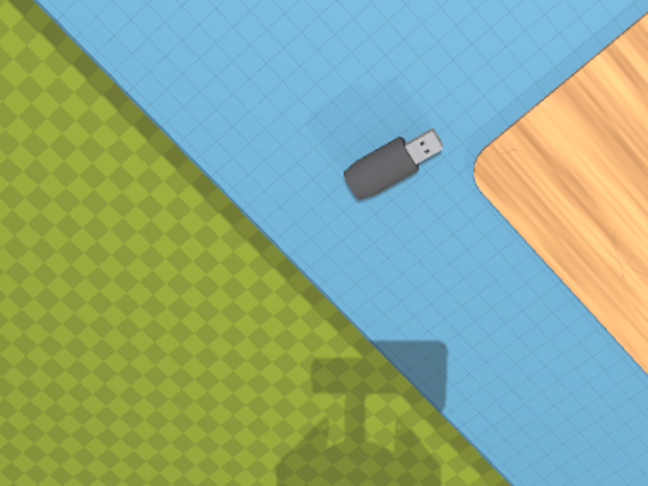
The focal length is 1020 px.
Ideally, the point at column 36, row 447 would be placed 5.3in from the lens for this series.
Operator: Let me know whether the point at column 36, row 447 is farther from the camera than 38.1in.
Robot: yes
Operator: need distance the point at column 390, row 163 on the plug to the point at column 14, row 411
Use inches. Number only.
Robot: 41.4
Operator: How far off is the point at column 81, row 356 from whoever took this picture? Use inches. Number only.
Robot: 50.2
